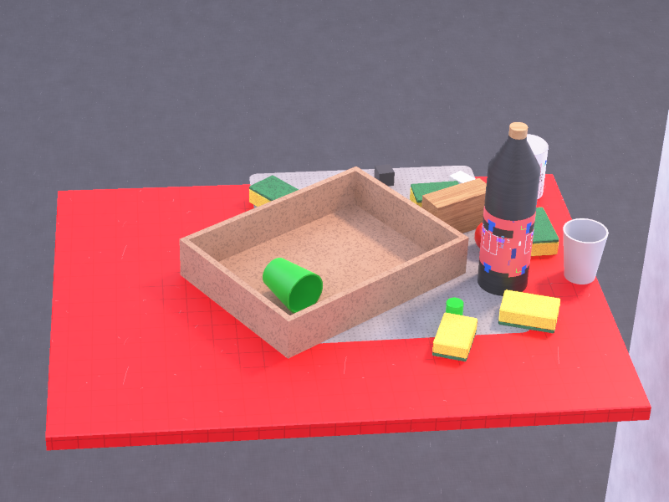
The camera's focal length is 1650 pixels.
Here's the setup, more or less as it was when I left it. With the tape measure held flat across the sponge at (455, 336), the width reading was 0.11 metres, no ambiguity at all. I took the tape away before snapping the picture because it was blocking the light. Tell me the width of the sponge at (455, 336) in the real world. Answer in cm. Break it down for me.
Physical span ≈ 11.0 cm (from the question)
No estimate is needed, so the answer is 11.0 cm.
